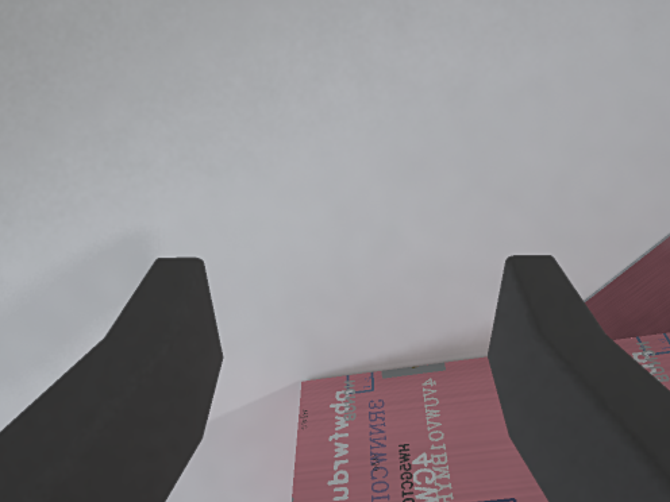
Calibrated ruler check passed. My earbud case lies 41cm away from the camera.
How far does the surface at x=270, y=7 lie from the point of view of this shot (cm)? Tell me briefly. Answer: Approximately 14.8cm.
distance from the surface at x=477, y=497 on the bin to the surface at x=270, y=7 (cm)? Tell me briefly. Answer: Roughly 15.6cm in a straight line.
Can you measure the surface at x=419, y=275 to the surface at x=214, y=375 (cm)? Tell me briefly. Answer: Around 11.8cm, point to point.
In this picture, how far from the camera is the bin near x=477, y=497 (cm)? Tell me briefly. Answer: 17.7cm, roughly.
